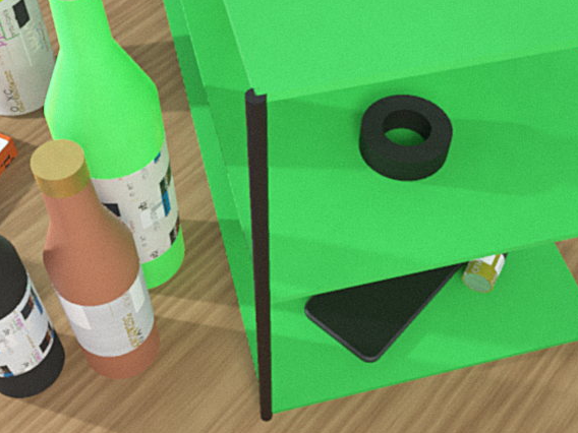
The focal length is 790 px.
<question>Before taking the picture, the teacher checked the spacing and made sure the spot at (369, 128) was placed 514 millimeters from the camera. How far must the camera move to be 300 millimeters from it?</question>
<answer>214 millimeters.</answer>
